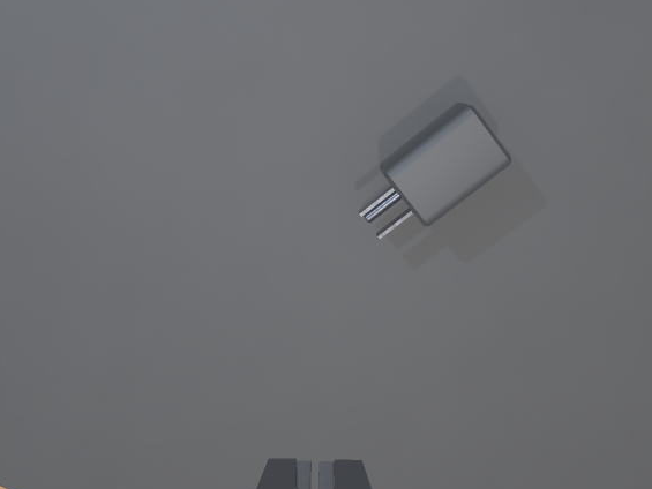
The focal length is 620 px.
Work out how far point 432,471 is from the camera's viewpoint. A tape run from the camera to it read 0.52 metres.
That's 0.52 metres.
